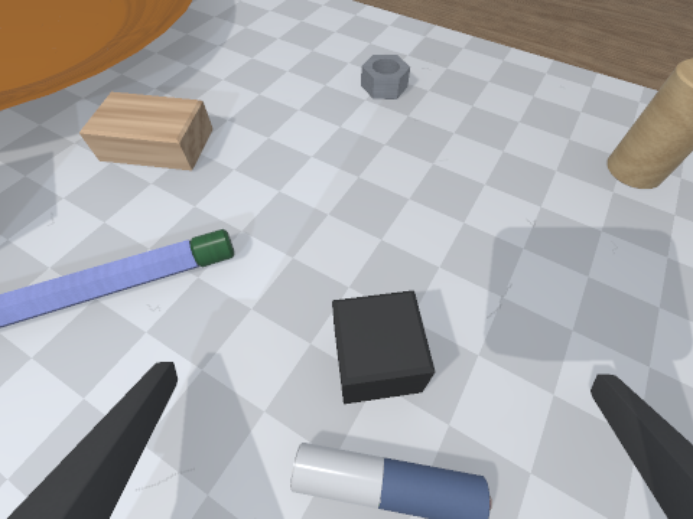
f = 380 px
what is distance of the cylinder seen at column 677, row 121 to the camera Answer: Approximately 12.2 cm.
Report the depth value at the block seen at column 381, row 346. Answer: Approximately 9 cm.
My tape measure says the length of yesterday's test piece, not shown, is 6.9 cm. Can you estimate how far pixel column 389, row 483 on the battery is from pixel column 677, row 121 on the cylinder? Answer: Approximately 14.2 cm.
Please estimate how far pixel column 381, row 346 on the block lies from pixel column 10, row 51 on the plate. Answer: Approximately 23.3 cm.
